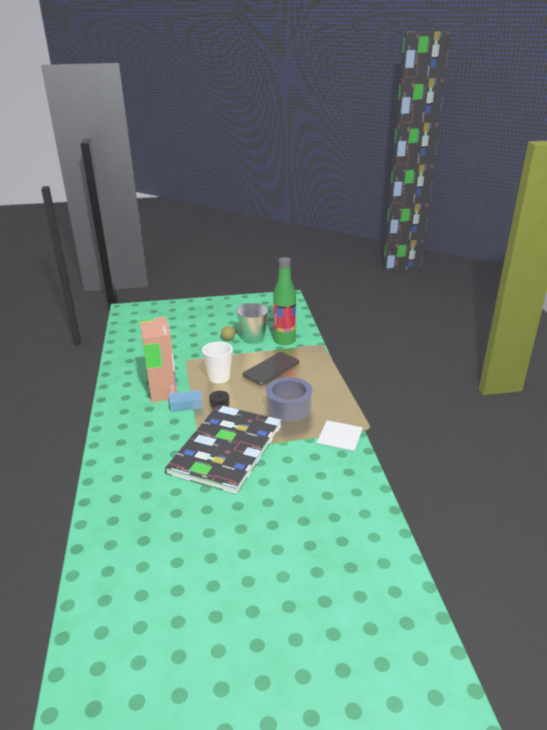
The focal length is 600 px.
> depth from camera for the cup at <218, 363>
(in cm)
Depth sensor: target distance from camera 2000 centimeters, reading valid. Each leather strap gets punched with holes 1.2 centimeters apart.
2000 centimeters can't be right. It looks like about 140.6 centimeters.
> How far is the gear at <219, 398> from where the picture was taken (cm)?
Estimated at 134.8 centimeters.
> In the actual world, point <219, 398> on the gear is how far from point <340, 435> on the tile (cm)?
approx 28.6 centimeters
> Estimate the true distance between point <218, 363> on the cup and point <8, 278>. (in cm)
roughly 311.6 centimeters
